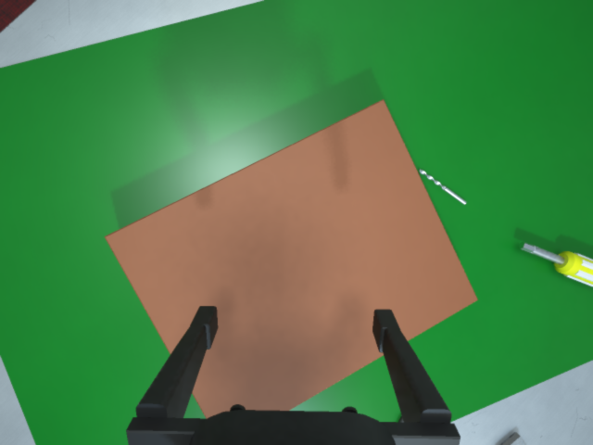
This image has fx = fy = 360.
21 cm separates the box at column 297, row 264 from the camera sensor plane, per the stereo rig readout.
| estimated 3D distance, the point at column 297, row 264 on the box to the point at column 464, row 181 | 13 cm |
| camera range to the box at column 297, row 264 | 21 cm |
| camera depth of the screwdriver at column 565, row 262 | 25 cm |
